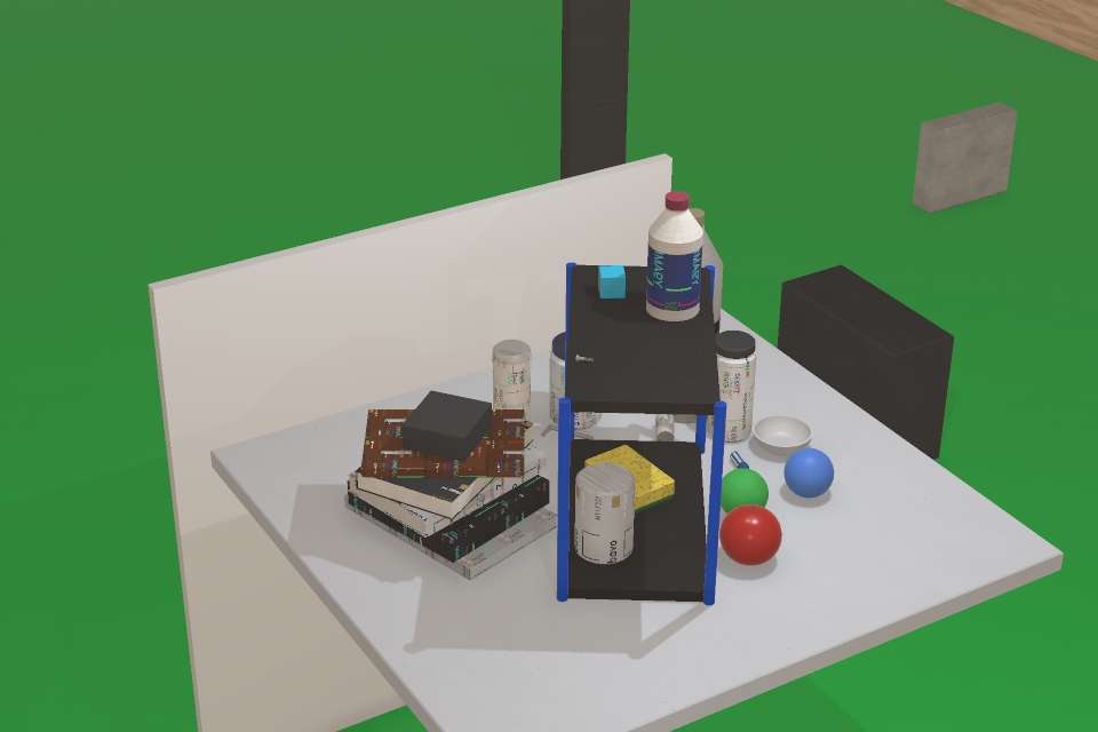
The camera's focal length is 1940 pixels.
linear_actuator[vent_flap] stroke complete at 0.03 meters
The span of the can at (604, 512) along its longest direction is 0.13 meters.
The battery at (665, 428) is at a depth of 2.71 meters.
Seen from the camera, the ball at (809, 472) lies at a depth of 2.56 meters.
